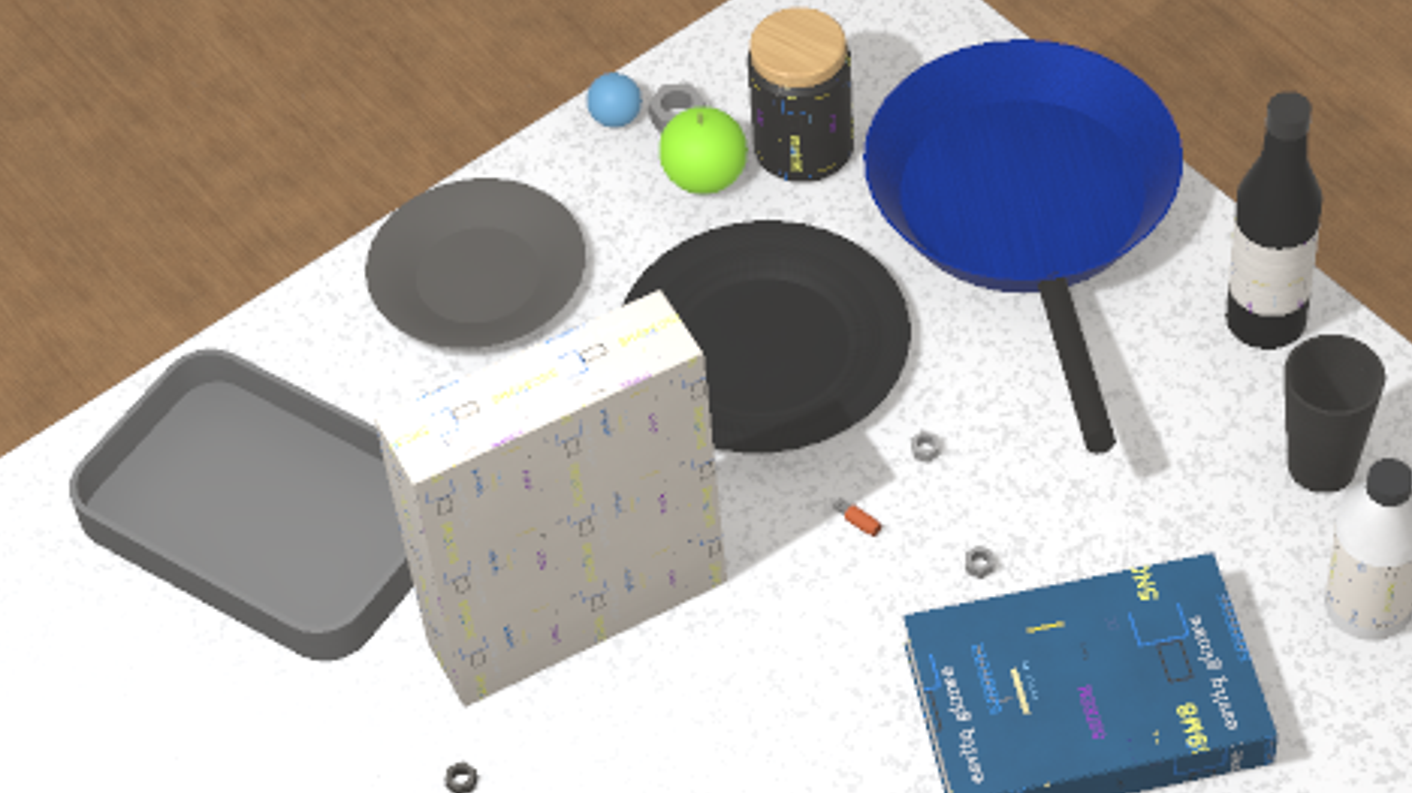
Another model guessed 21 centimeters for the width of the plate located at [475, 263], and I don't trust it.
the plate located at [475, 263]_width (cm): 16
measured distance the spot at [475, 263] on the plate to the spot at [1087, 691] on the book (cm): 60
